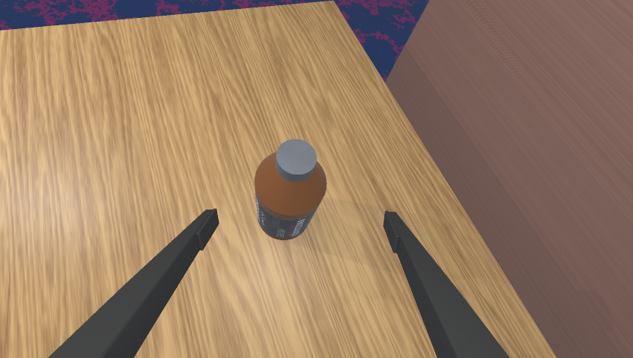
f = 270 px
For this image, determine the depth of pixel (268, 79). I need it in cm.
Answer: It's about 40.9 centimetres away.
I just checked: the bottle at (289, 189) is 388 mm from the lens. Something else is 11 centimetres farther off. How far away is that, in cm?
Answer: That comes to 49.8 centimetres.
